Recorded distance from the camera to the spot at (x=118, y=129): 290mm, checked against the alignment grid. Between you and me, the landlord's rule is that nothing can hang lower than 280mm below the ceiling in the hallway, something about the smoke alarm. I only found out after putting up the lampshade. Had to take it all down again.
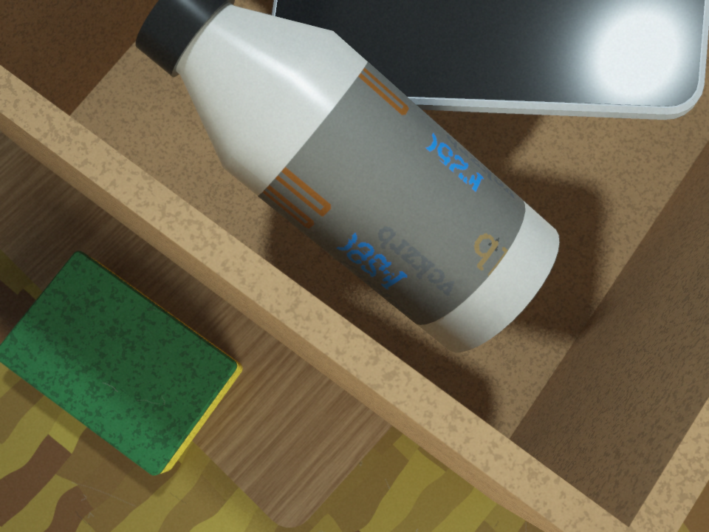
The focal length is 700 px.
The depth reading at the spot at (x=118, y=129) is 290mm.
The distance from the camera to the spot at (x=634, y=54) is 171mm.
